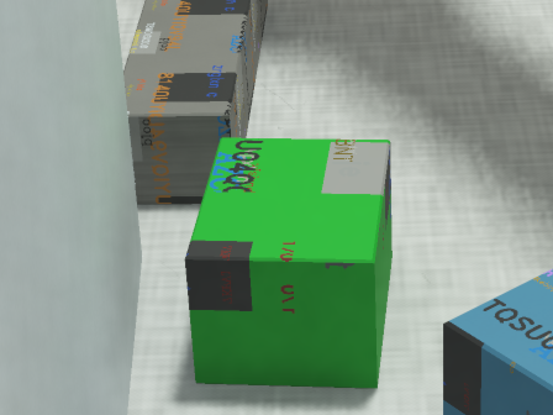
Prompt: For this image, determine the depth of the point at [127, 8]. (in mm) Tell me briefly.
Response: The camera is 853 millimeters from the point at [127, 8].

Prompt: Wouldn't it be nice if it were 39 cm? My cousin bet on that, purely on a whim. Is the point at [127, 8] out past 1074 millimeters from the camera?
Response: no

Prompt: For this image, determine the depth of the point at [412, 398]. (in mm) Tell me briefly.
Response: The camera is 576 millimeters from the point at [412, 398].

